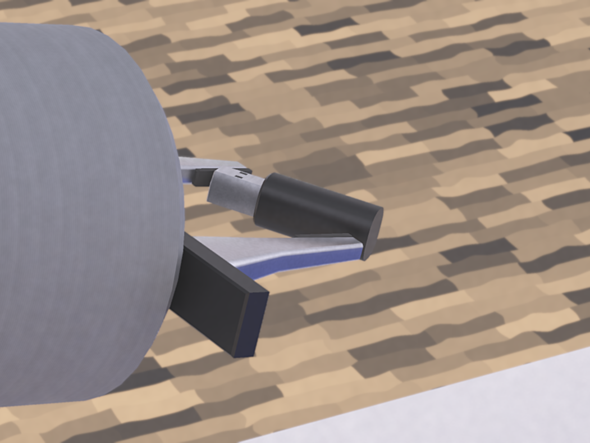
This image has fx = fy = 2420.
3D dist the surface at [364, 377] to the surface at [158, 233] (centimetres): 203
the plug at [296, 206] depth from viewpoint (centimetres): 55
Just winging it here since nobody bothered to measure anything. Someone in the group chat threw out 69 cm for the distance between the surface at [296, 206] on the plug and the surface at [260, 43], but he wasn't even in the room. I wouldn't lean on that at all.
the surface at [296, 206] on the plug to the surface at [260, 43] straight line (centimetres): 262
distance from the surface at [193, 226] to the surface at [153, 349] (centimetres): 25
